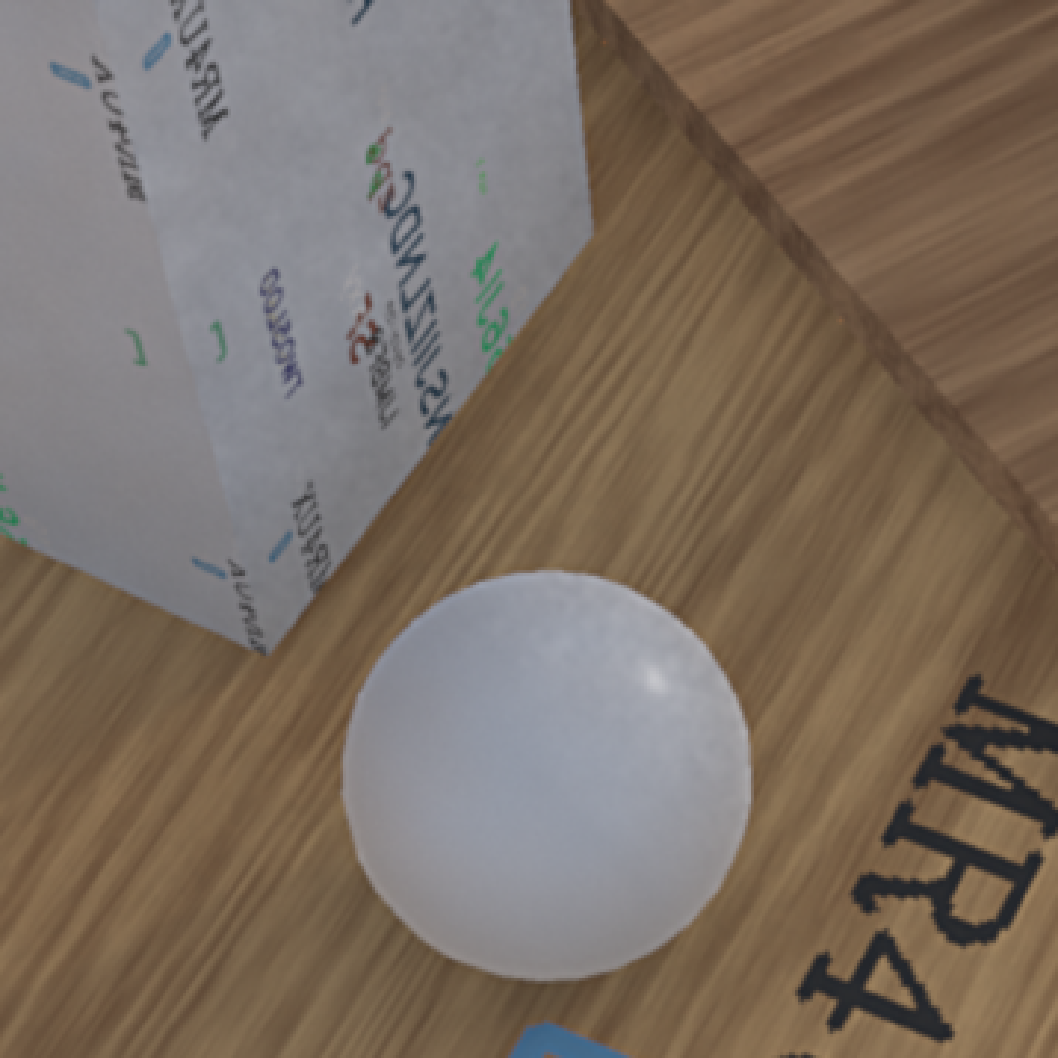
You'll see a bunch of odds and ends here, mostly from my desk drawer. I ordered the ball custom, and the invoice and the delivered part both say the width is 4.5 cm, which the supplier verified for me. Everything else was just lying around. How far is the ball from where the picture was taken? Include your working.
Physical span ≈ 4.5 cm, as given
Opposite edges: (344, 775), (749, 775)
Apparent span = 749 − 344 = 405 px
Focal length ≈ 3240 px
Distance = focal length × physical span ÷ apparent span = 3240 × 4.5 ÷ 405 = 36.0 cm
